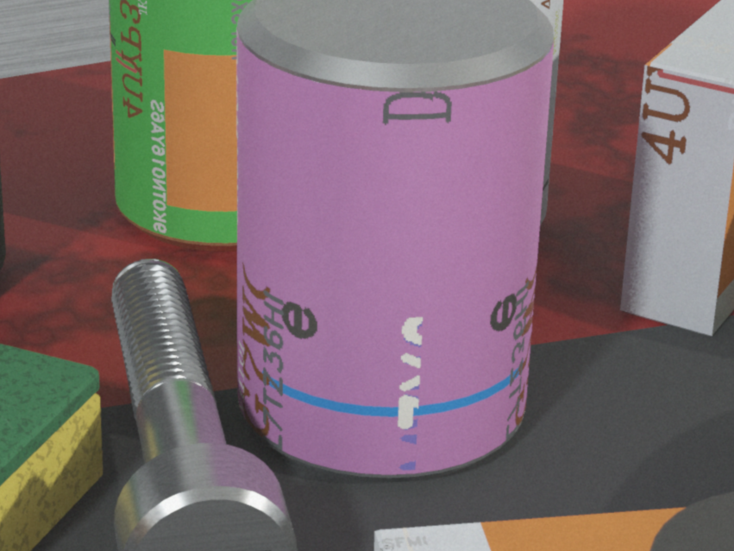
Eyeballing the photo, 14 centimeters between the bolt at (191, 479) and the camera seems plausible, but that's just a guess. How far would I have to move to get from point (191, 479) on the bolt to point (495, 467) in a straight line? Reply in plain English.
The Euclidean distance from point (191, 479) on the bolt to point (495, 467) measures 10 centimeters.
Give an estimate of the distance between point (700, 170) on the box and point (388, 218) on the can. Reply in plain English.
The segment joining point (700, 170) on the box and point (388, 218) on the can has a length of 12 centimeters.
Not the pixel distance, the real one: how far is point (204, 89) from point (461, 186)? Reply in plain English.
In the real scene, point (204, 89) and point (461, 186) are separated by 14 centimeters, point to point.
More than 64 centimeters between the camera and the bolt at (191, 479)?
No.
